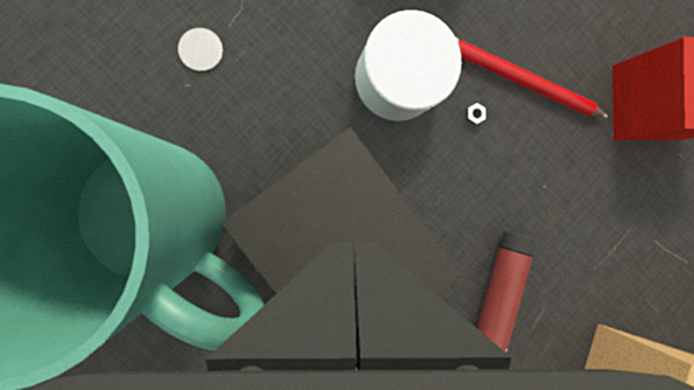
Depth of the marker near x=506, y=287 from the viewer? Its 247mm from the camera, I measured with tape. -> The distance between the lens and the marker near x=506, y=287 is 247mm.
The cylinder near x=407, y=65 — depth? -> The range from the camera to the cylinder near x=407, y=65 is 219mm.
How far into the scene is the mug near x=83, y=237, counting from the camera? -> The depth at the mug near x=83, y=237 is 229mm.
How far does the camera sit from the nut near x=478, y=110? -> In camera coordinates, the nut near x=478, y=110 has a depth of 261mm.
